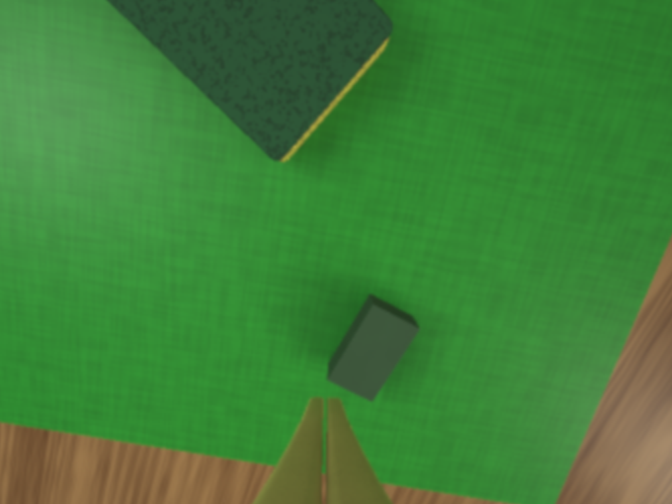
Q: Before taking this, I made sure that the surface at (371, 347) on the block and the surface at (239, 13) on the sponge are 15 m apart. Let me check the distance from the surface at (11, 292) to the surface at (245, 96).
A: 16.4 cm
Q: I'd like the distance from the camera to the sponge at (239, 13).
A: 17.1 cm
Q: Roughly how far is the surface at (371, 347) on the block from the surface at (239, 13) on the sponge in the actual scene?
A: It looks closer to 15 cm, so I'd double-check that 15 m.
